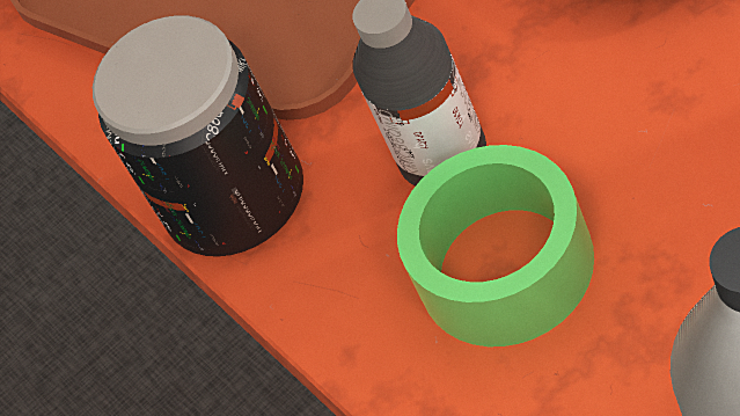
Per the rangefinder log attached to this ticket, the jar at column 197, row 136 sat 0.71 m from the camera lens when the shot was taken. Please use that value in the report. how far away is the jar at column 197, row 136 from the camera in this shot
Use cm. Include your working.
Distance ≈ 71.0 cm (from the question)
There's nothing to calculate: the depth is 71.0 cm.
